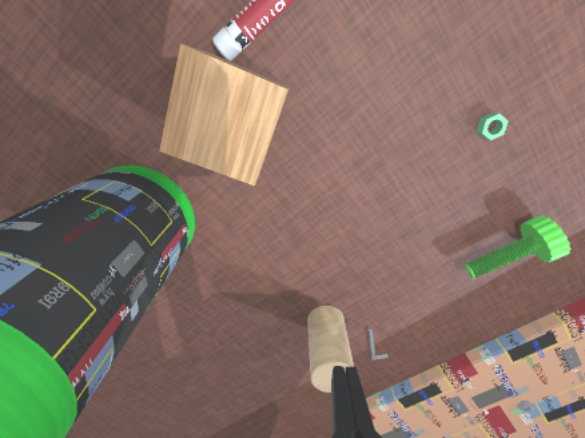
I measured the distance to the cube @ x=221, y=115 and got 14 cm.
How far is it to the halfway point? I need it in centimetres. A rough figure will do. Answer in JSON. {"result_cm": 7}
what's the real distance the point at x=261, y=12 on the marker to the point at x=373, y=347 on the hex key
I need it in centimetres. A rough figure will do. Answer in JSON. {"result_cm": 24}
